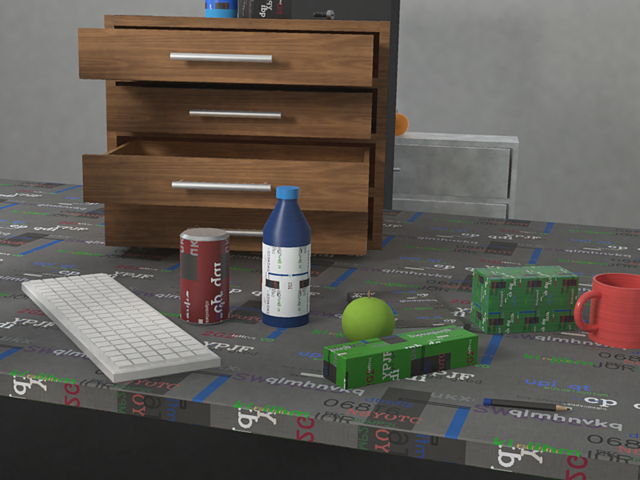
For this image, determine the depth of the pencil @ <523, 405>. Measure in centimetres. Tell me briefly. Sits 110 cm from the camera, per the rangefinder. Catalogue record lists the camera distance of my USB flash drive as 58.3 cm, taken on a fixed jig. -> Measured from the camera, the pencil @ <523, 405> is 110 cm away.
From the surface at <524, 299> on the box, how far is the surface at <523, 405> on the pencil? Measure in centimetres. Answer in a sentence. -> A string stretched from the surface at <524, 299> on the box to the surface at <523, 405> on the pencil would measure 28.6 cm.
